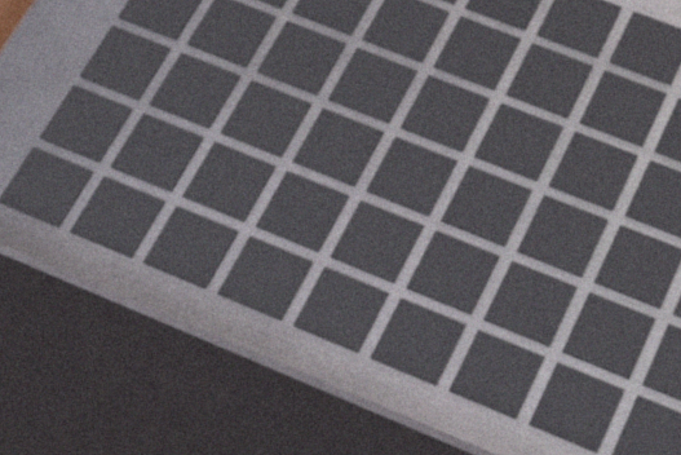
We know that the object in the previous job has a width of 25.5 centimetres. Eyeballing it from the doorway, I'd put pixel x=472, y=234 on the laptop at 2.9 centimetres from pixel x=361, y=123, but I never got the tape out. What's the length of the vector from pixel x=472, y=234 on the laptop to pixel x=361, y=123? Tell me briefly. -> About 3.9 centimetres apart.
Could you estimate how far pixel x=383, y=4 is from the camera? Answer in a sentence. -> It's about 45.9 centimetres away.
